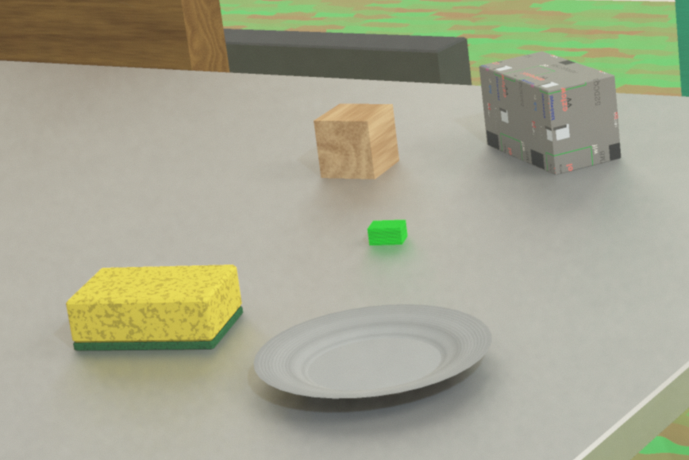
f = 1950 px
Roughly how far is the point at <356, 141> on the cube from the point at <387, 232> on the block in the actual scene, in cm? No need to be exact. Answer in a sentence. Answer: In the real scene, the point at <356, 141> on the cube and the point at <387, 232> on the block are separated by 19 centimetres, point to point.
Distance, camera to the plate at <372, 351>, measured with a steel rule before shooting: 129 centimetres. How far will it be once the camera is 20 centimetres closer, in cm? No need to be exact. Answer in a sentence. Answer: That would be 109 centimetres.
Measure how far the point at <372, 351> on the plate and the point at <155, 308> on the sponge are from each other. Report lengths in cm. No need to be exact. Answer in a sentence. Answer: The vector from the point at <372, 351> on the plate to the point at <155, 308> on the sponge has a length of 16 centimetres.
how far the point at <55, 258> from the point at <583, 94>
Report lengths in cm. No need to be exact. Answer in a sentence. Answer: Measured point to point, the point at <55, 258> and the point at <583, 94> are 45 centimetres apart.
